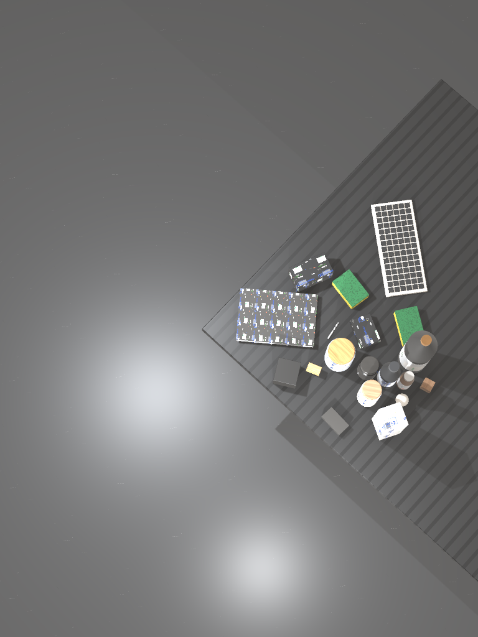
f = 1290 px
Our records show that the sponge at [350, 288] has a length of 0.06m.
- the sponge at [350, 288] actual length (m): 0.06
